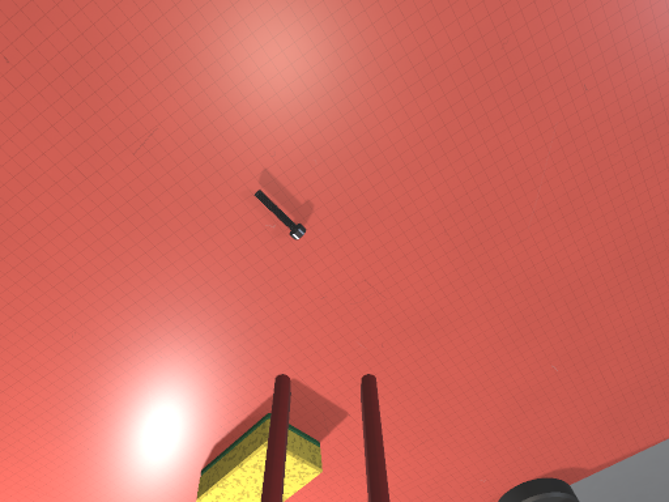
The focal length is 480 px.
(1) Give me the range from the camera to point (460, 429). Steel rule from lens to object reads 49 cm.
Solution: 49 cm
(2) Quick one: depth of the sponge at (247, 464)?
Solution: around 43.1 cm
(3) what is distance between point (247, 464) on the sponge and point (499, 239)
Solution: around 29.3 cm
